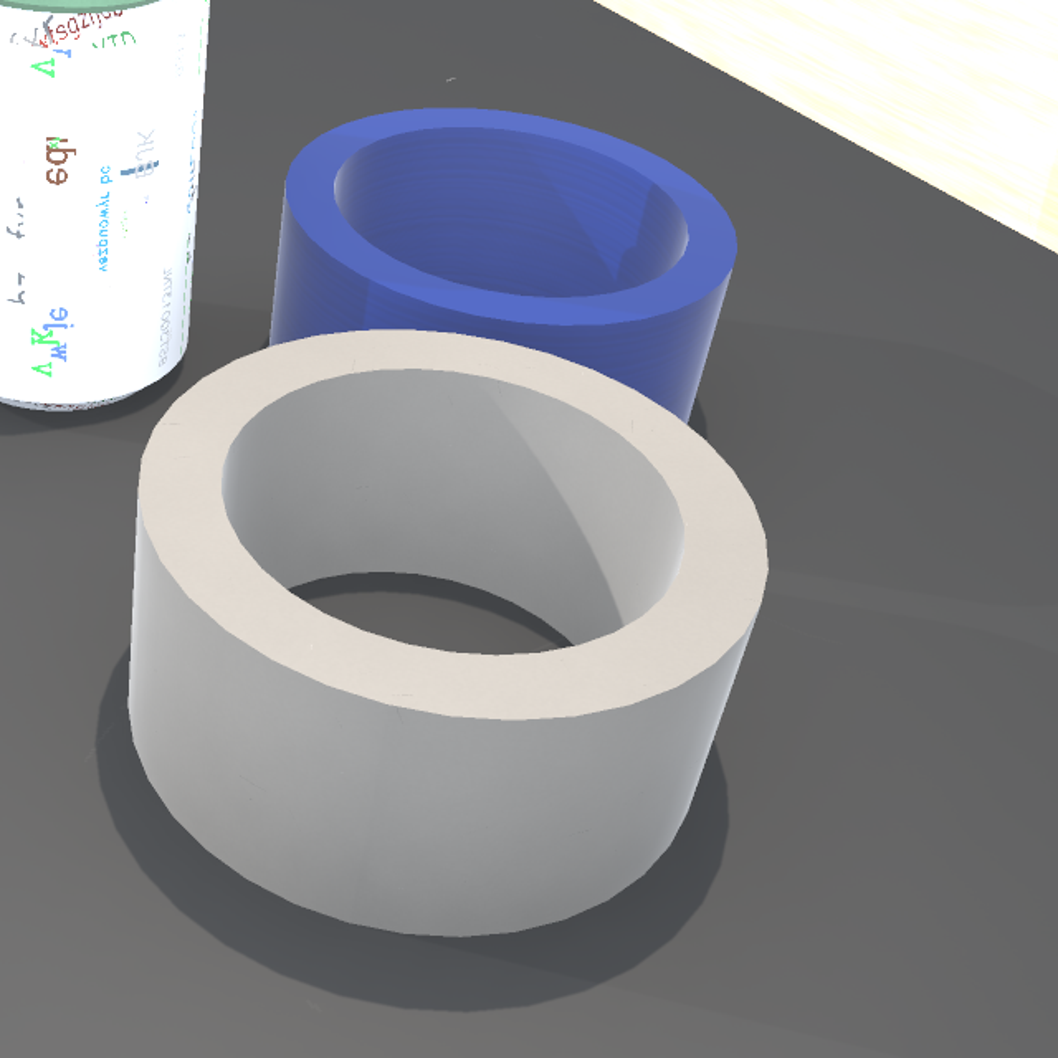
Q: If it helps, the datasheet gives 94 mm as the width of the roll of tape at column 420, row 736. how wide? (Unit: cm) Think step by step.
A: True size ≈ 9.4 cm (as stated)
So the width is 9.4 cm.
